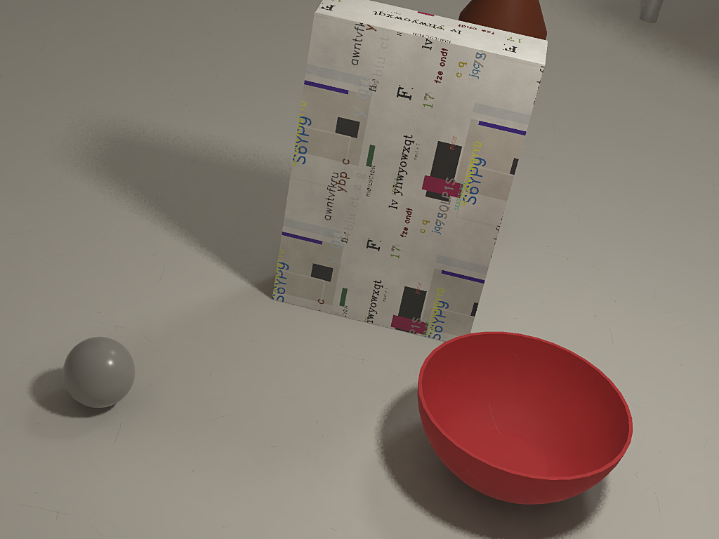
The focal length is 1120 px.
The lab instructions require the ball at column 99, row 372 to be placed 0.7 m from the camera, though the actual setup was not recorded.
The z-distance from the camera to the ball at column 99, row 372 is 0.871 m.
